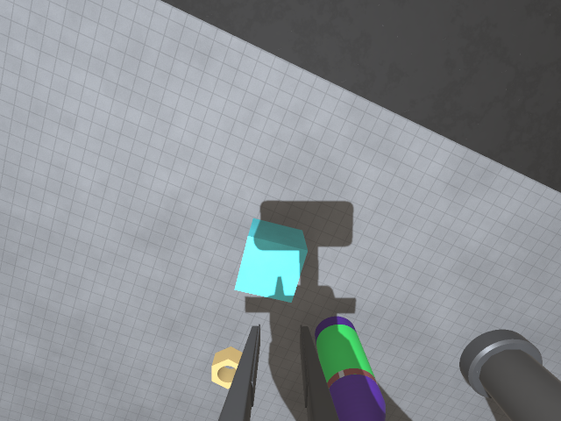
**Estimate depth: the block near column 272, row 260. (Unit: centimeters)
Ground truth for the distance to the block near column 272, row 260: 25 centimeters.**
25 centimeters.

